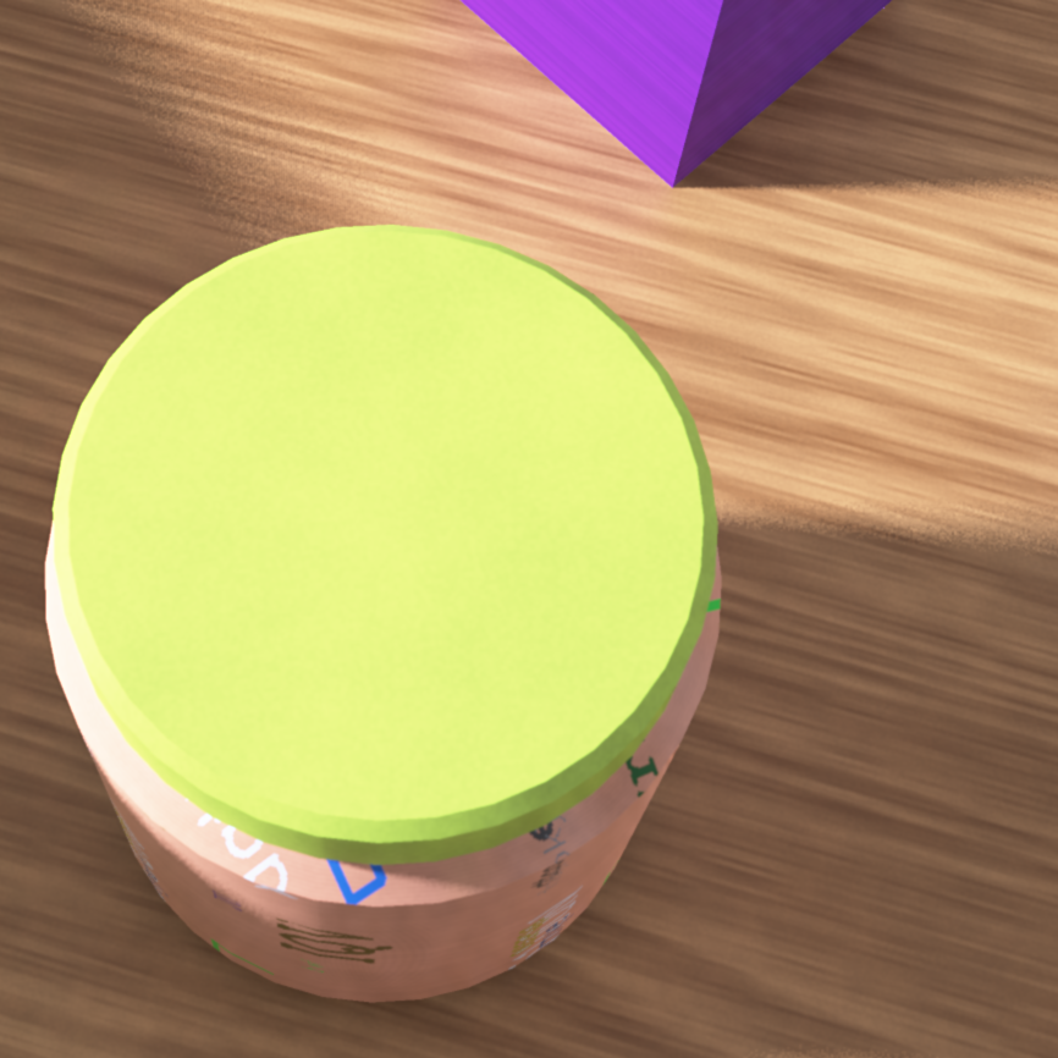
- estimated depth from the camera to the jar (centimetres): 23.8
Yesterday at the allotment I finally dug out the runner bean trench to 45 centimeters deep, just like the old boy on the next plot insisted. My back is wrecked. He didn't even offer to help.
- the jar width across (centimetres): 8.1
